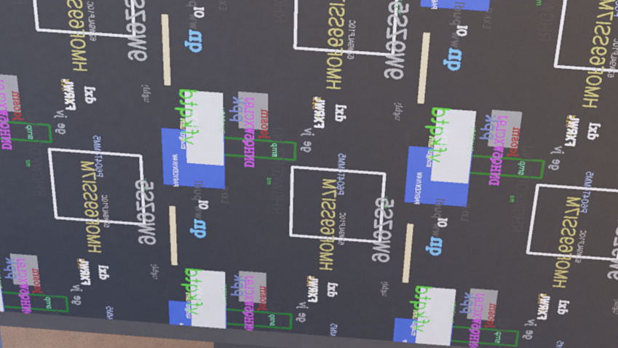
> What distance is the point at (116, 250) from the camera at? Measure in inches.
32
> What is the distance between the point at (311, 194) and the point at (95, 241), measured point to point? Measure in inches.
4.2
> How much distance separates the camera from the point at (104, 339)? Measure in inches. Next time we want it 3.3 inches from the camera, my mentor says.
39.3
